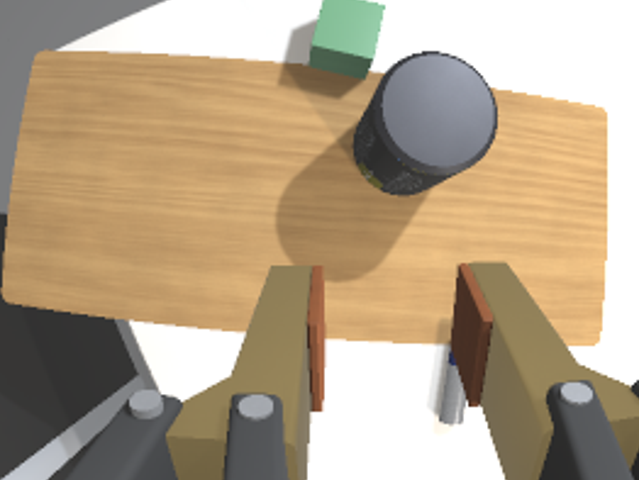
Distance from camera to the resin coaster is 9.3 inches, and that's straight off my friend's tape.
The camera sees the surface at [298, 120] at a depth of 16 inches.
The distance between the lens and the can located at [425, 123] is 11 inches.
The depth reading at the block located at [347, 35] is 14 inches.
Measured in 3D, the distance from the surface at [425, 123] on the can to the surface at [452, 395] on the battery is 8 inches.
